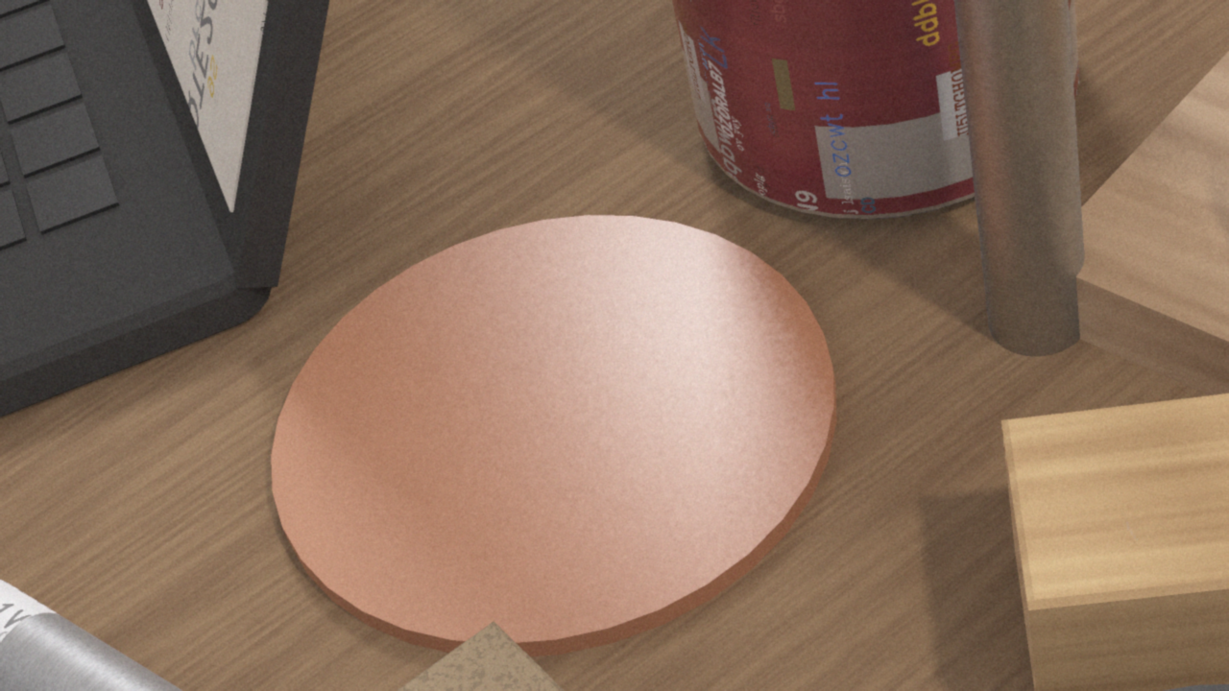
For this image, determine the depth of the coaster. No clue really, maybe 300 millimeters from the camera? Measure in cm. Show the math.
Real span ≈ 10.0 cm
Endpoints: (285, 531), (825, 342)
Span in the image = √((825 - 285)² + (531 - 342)²) = 572 px
Focal length ≈ 2470 px
Depth = focal length × real span / span in the image = 2470 × 10.0 / 572 = 43.2 cm
